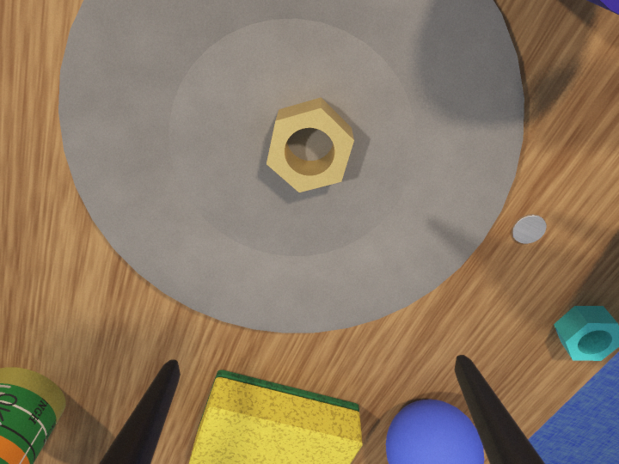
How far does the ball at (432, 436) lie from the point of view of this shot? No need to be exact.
Approximately 0.29 metres.
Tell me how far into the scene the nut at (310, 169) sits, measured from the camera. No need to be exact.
Approximately 0.23 metres.
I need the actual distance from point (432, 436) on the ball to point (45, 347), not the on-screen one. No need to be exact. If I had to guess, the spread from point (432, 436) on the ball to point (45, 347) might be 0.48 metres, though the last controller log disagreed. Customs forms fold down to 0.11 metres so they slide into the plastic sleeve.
Approximately 0.27 metres.
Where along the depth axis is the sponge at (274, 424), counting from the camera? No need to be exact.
Approximately 0.31 metres.
